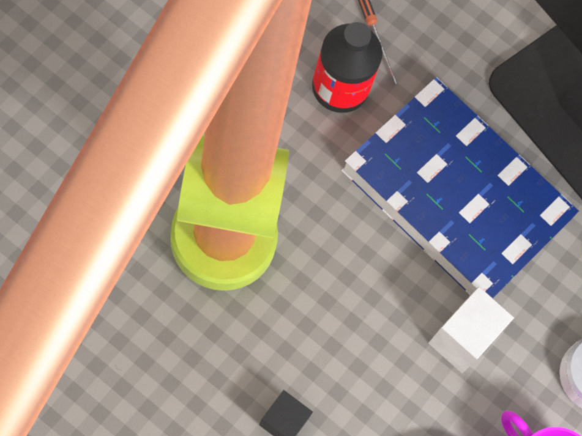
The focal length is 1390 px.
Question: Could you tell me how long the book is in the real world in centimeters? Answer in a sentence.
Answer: The span of the book along its longest direction is 23 cm.

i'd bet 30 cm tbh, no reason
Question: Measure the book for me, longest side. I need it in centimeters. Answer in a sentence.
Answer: The overall length of the book works out to 23 cm.

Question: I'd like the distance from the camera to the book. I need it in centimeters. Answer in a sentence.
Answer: Seen from the camera, the book lies at a depth of 160 cm.

